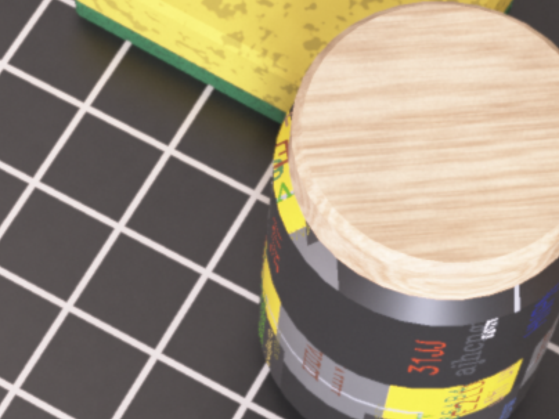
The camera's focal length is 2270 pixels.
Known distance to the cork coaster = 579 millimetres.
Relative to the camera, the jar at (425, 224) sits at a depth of 441 millimetres.
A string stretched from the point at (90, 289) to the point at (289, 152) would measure 104 millimetres.
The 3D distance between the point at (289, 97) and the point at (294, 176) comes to 99 millimetres.
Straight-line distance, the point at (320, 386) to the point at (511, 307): 64 millimetres.
